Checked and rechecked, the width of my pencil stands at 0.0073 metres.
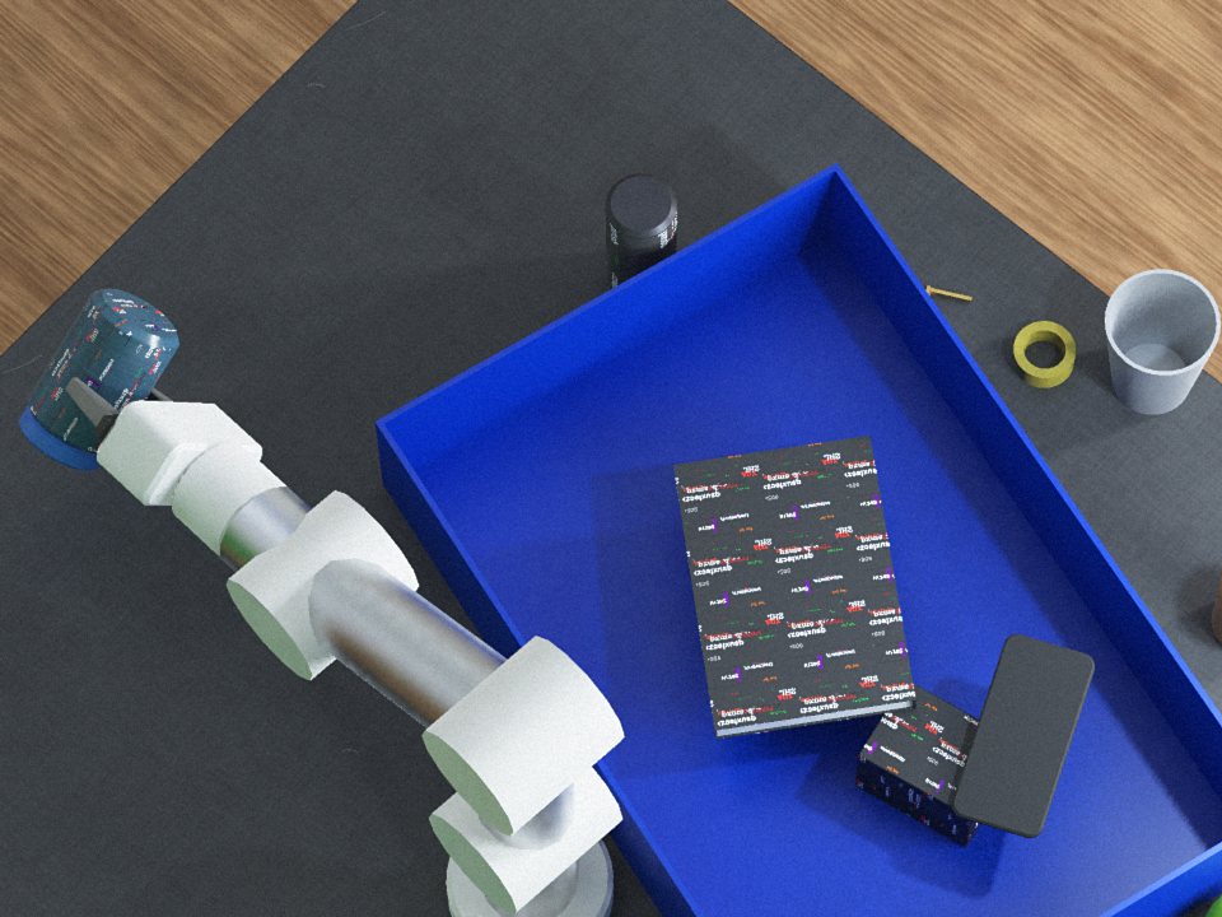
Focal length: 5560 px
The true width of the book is 0.15 metres.
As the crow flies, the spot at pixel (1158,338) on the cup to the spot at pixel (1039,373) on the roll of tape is 0.1 metres.
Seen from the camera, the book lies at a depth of 4.06 metres.
